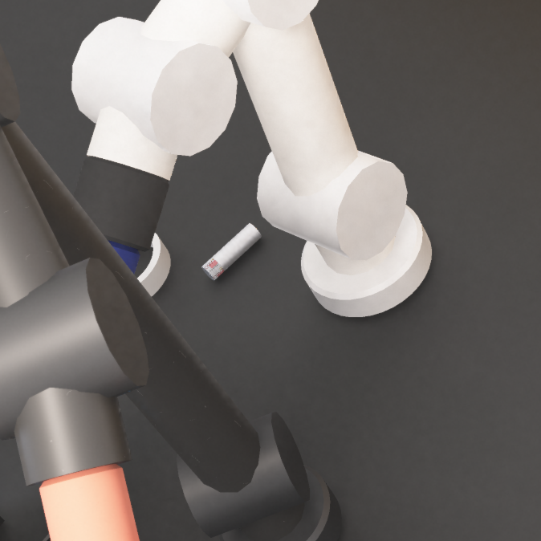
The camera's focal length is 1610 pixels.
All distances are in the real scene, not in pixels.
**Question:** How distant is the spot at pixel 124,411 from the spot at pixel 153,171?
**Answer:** Roughly 0.34 m in a straight line.

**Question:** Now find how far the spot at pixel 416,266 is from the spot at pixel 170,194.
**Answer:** Looks like 0.34 m.

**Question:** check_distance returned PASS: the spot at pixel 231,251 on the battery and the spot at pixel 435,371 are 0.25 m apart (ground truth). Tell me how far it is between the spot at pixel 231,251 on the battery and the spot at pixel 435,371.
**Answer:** Straight line: 0.25 m.

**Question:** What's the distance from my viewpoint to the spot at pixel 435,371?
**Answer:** The depth is 1.3 m.

